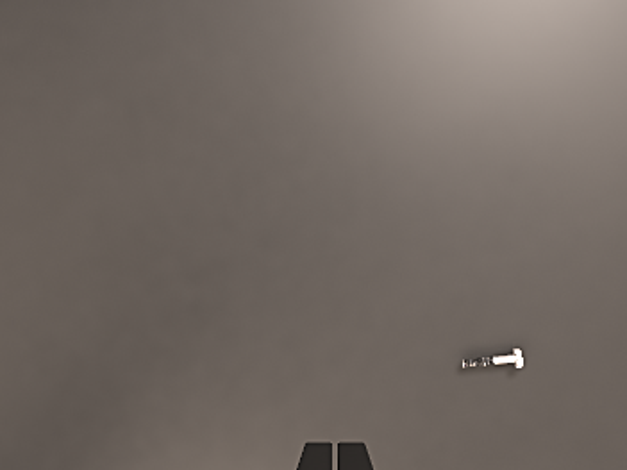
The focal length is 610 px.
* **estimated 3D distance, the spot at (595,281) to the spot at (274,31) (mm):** 157
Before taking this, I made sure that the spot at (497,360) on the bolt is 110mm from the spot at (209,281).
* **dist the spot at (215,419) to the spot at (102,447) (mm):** 45
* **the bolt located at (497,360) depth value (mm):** 219
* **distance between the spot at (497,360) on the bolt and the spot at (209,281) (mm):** 110
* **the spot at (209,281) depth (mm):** 233
